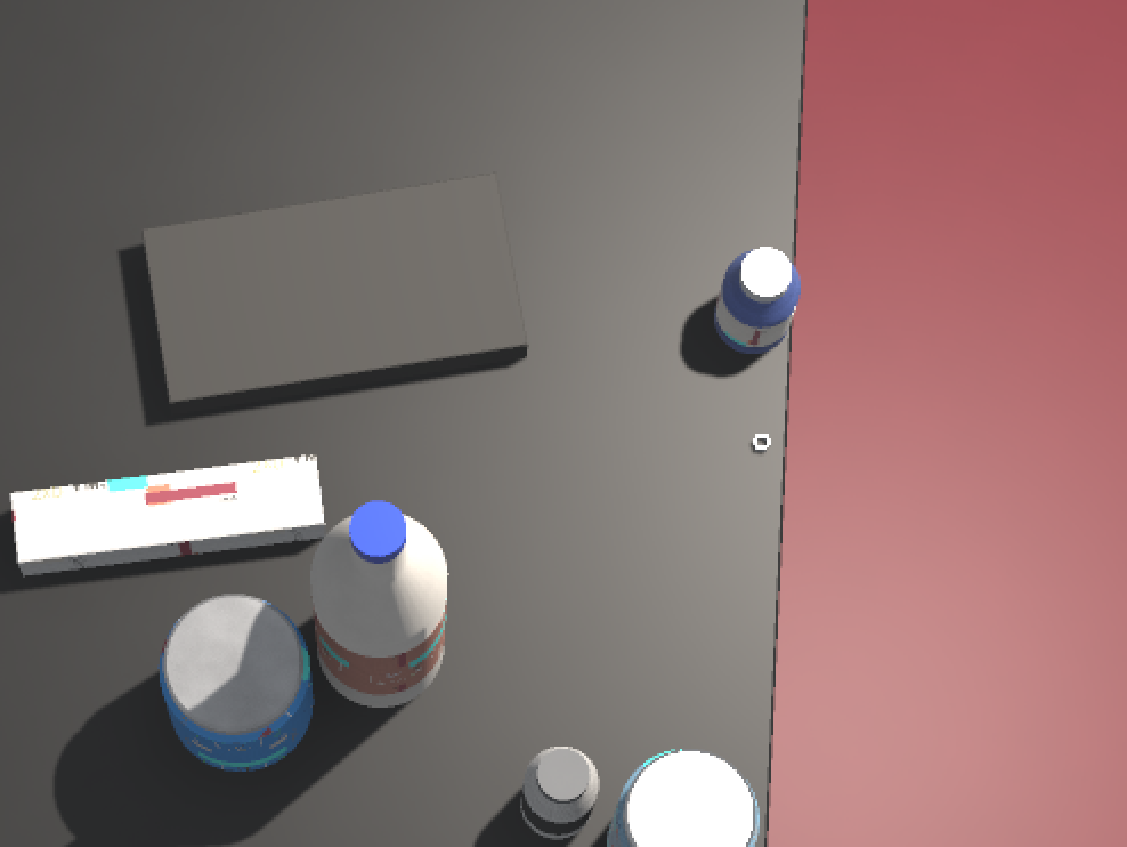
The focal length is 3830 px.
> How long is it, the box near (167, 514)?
18cm
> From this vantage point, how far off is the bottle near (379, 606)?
208cm
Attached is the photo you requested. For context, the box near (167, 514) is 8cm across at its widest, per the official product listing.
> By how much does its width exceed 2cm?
6cm
